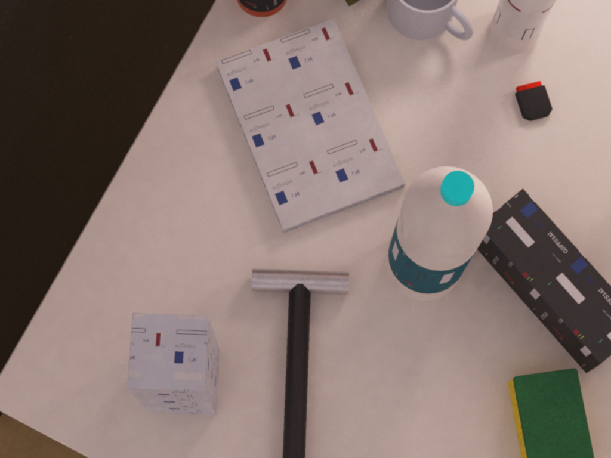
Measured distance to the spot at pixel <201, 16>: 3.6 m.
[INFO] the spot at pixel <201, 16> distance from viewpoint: 3.6 m.
